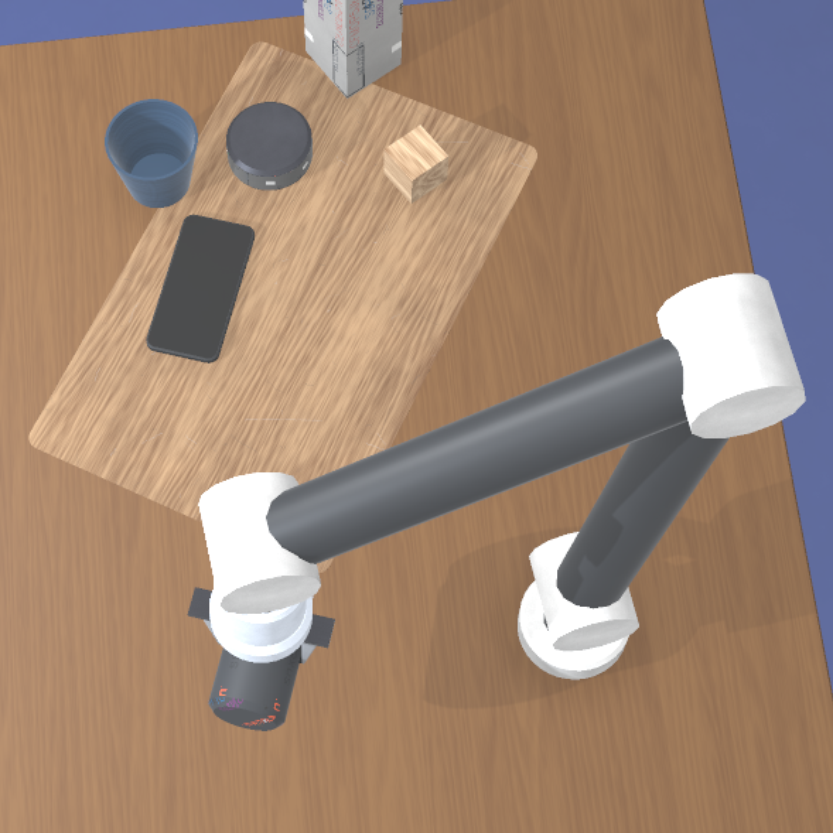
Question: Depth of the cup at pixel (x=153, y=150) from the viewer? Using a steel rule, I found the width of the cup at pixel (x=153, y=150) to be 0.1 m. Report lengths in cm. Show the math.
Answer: Real size ≈ 10.0 cm (from the question)
Endpoints: (106, 153), (194, 153)
Apparent size = 194 - 106 = 88 px
Focal length ≈ 2000 px
Depth = focal length × real size / apparent size = 2000 × 10.0 / 88 = 227.3 cm
